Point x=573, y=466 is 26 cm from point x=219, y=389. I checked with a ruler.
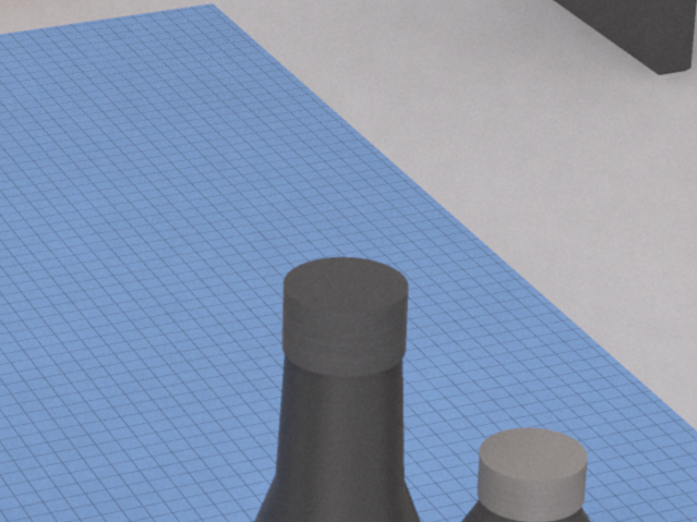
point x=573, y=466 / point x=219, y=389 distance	26 cm
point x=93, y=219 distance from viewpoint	98.8 cm
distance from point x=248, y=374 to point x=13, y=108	21.3 cm
